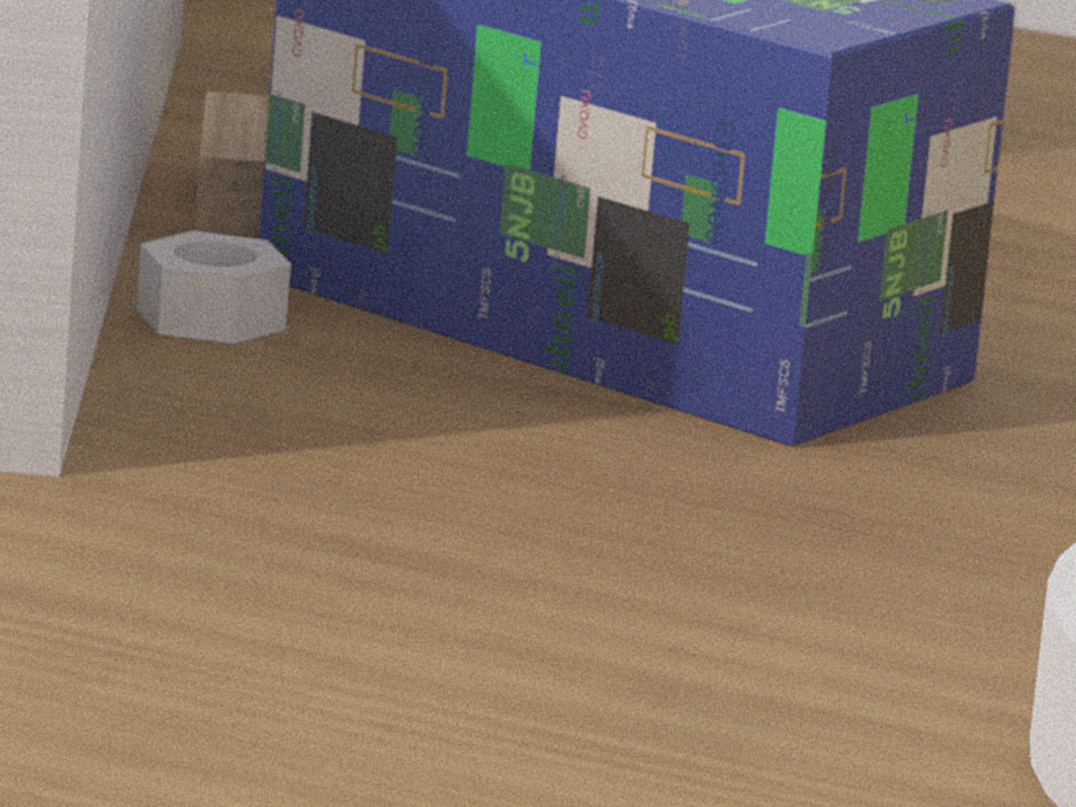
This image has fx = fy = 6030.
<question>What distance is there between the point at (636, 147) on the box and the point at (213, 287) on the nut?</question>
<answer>approx 3.4 inches</answer>
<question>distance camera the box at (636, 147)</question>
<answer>Somewhere near 44.3 inches.</answer>
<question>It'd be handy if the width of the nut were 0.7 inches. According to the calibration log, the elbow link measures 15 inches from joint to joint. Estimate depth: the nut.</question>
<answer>The nut sits about 45.3 inches away.</answer>
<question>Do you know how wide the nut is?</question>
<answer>Roughly 1.1 inches.</answer>
